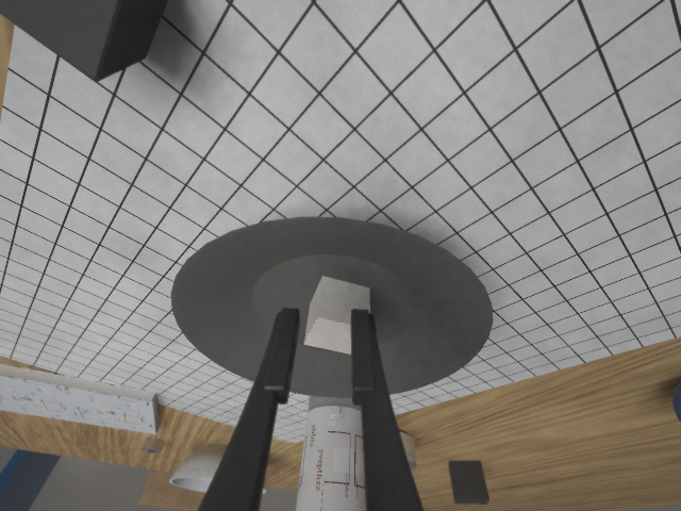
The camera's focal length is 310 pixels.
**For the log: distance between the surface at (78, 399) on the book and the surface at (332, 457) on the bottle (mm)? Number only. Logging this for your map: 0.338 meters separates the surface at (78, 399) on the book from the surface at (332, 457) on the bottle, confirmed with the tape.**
338

